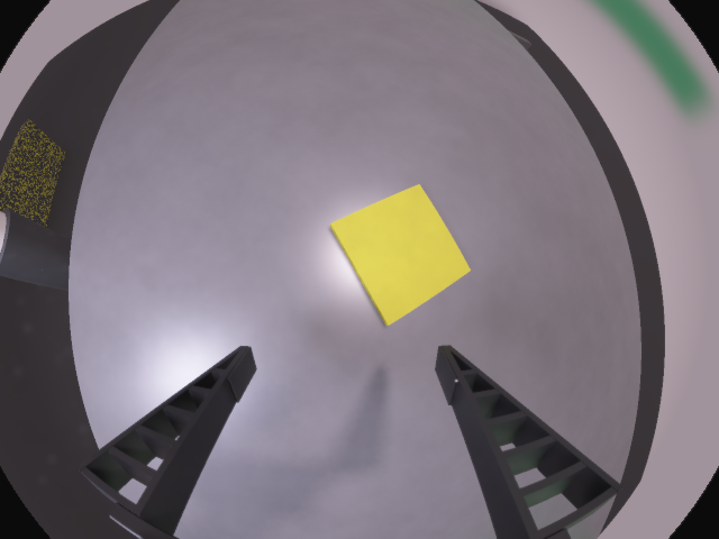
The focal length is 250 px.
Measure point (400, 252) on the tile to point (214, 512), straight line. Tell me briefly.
Roughly 26.2 cm in a straight line.

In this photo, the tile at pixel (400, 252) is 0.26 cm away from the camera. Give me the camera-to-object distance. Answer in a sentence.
0.26 cm can't be right. It looks like about 17.5 cm.

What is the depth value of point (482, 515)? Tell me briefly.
Maybe 14.9 cm.

